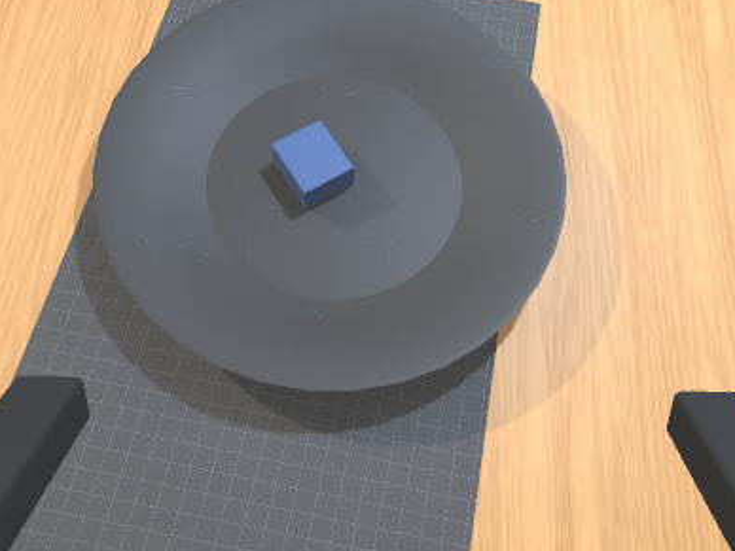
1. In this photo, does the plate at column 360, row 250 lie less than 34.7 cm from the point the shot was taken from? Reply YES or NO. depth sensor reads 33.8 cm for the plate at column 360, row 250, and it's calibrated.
YES
